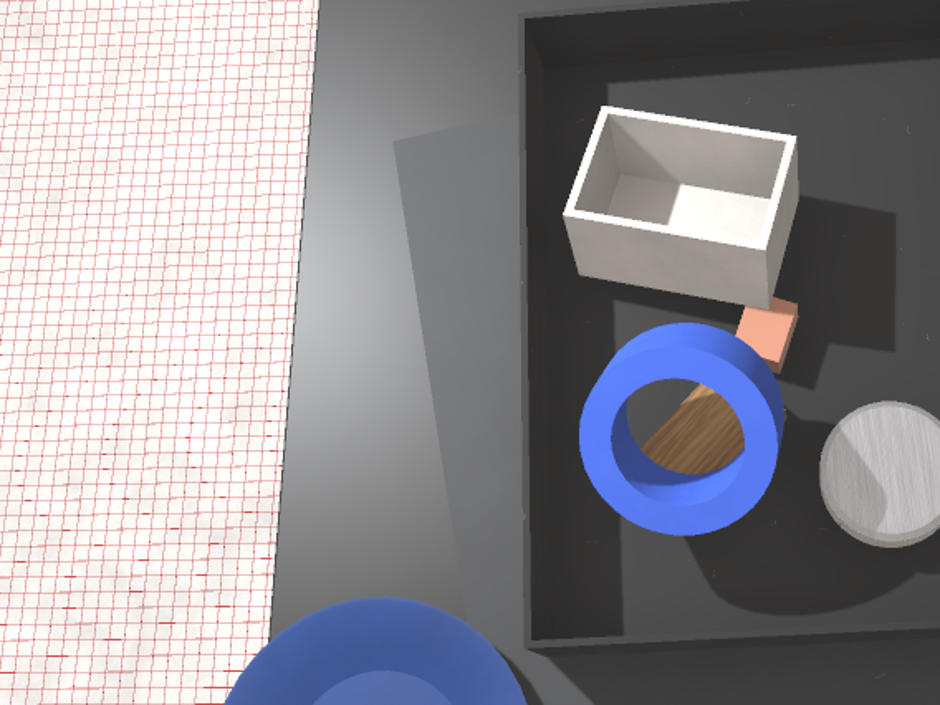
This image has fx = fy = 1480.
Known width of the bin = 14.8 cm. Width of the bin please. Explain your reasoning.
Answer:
Real size ≈ 14.8 cm (as stated)
Answer: 14.8 cm
